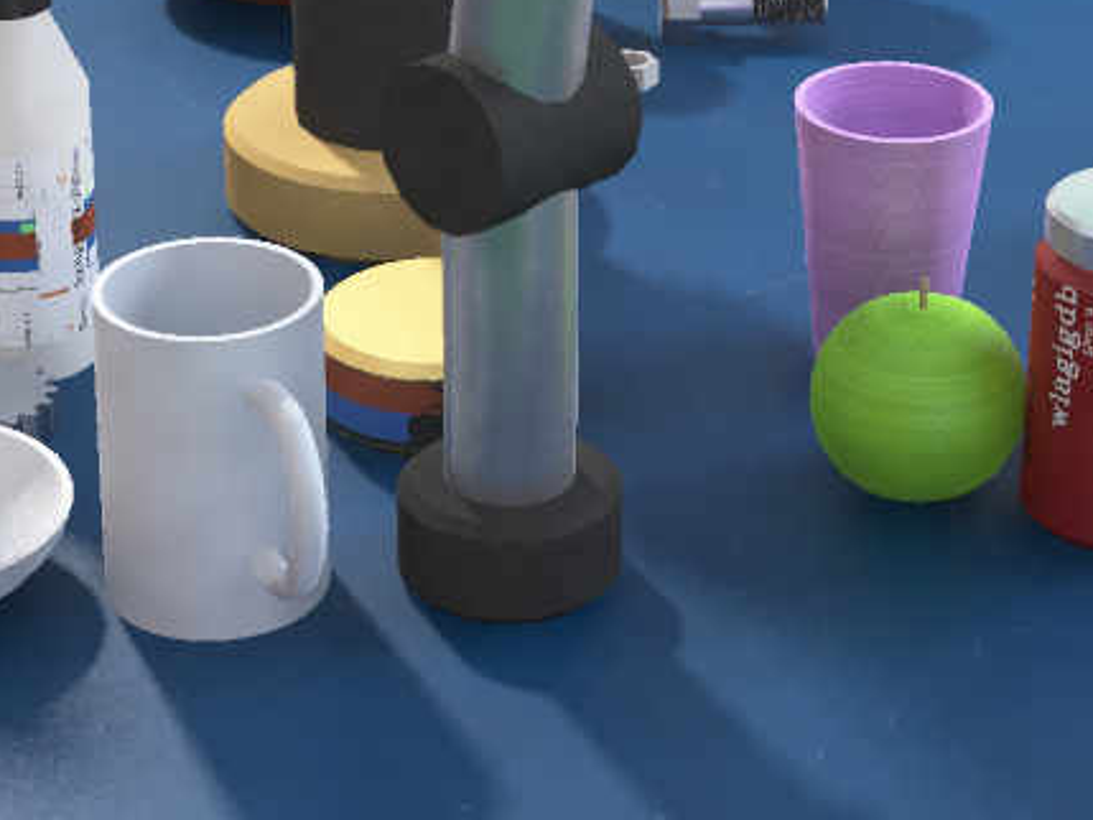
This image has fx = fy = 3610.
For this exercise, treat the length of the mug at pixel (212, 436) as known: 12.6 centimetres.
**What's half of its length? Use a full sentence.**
It works out to 6.3 centimetres.

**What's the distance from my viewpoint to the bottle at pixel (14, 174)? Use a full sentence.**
The camera sees the bottle at pixel (14, 174) at a depth of 124.2 centimetres.

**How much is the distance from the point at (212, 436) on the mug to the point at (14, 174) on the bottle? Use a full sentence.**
Measured point to point, the point at (212, 436) on the mug and the point at (14, 174) on the bottle are 18.6 centimetres apart.

